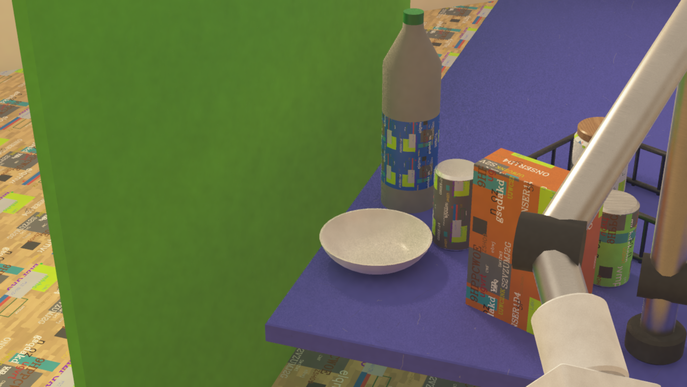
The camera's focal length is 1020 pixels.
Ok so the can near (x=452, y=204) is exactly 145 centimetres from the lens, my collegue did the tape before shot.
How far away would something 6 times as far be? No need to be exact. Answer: 870 centimetres.
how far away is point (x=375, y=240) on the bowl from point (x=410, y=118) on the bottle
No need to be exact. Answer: 19 centimetres.
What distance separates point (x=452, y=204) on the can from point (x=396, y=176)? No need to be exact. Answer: 14 centimetres.
